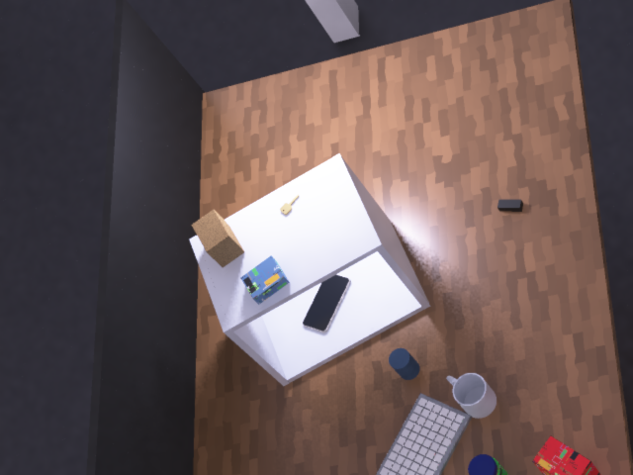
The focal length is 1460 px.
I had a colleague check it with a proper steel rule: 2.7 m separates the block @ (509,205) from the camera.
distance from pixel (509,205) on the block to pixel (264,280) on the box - 0.5 m
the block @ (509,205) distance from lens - 2.7 m
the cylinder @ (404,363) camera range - 2.6 m
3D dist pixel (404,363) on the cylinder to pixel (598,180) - 1 m
